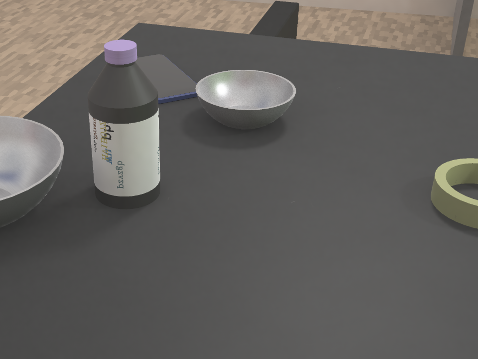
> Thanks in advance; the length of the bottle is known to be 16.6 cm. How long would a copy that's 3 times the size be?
49.8 cm.
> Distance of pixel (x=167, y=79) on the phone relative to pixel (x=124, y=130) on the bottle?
32.4 cm.
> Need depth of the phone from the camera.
97.6 cm.
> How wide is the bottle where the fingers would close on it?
6.6 cm.
